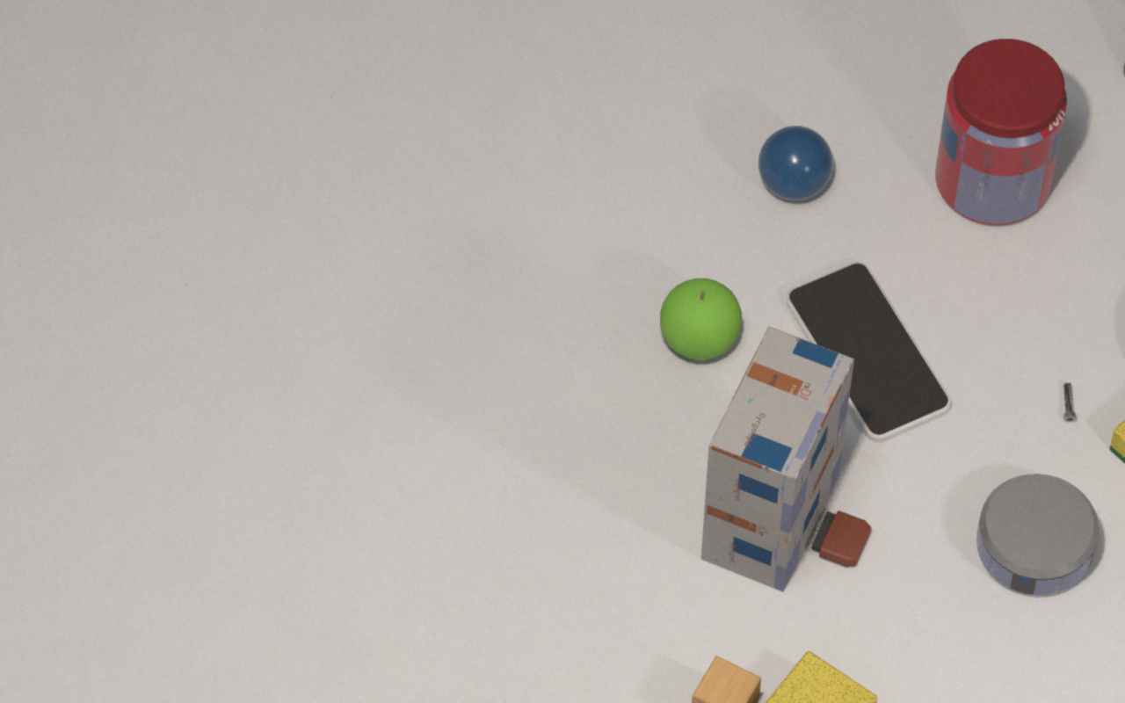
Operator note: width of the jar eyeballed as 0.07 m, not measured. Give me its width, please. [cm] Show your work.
Distance ~ 297.5 cm
Endpoints: (942, 122), (1059, 140)
Size in pixels = sqrt((1059 - 942)**2 + (140 - 122)**2) = 118 px
Focal length ~ 4030 px
Actual size = distance * size in pixels / focal length = 297.5 * 118 / 4030 = 8.7 cm
